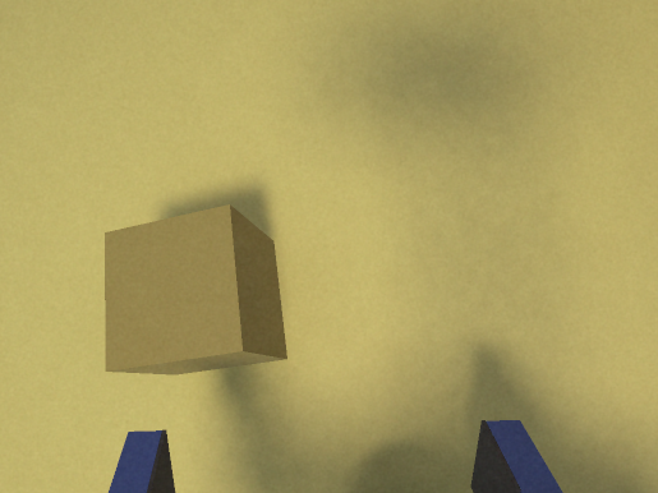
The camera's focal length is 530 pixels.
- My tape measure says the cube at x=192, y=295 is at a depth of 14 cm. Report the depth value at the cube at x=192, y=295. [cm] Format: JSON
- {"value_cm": 14}
